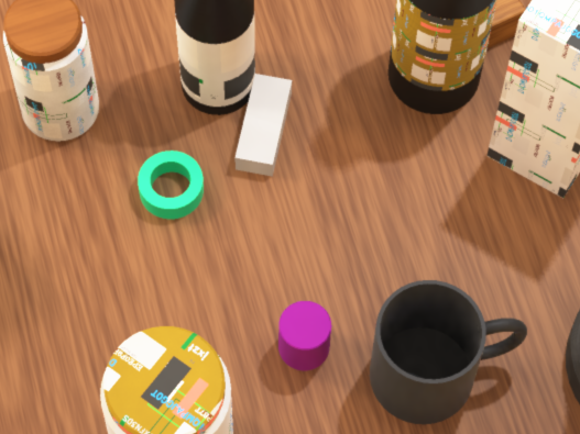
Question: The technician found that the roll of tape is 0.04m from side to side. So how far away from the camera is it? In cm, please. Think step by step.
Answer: Real size ≈ 4.0 cm (as stated)
Edges: (138, 189), (203, 180)
Size in the image = √((203 - 138)² + (189 - 180)²) = 66 px
Focal length ≈ 1830 px
Distance = focal length · real size / size in the image = 1830 · 4.0 / 66 = 110.9 cm
